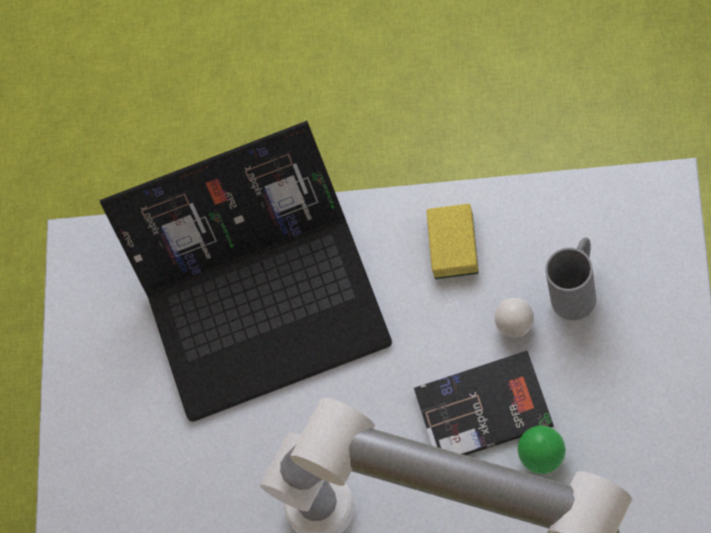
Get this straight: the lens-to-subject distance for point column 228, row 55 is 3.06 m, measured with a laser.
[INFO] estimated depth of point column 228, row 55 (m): 3.06
